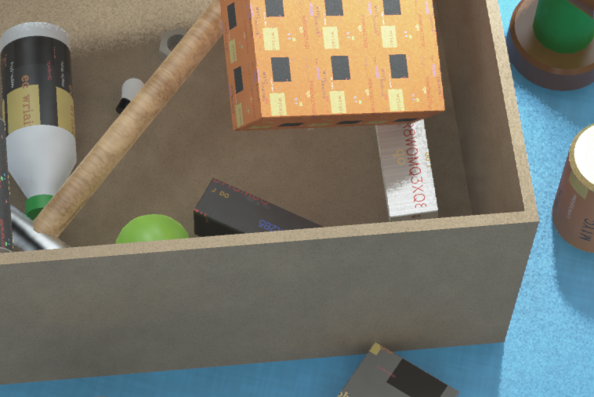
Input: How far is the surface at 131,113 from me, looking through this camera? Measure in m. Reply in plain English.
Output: I'd say 1.69 metres.
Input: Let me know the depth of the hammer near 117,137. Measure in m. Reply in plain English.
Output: Its depth is about 1.69 metres.
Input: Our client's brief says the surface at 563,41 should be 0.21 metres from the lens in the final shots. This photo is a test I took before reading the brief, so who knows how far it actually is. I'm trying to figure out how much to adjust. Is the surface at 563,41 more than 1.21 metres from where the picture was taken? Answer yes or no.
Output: Yes
